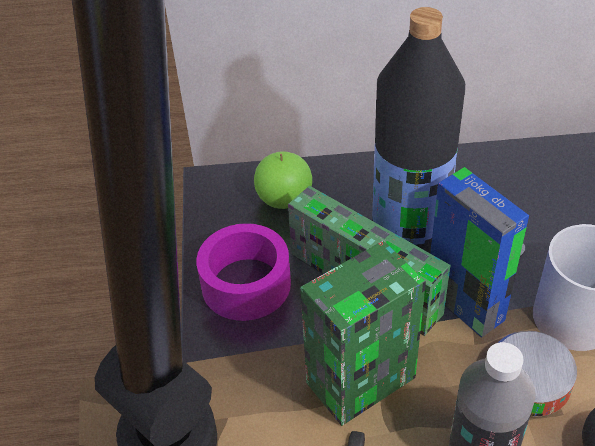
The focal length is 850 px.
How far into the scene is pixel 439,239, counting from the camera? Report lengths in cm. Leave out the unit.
87.9
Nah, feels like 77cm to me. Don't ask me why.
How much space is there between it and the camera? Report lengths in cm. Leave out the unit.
87.9
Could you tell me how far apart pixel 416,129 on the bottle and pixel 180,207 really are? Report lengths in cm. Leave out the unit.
117.8
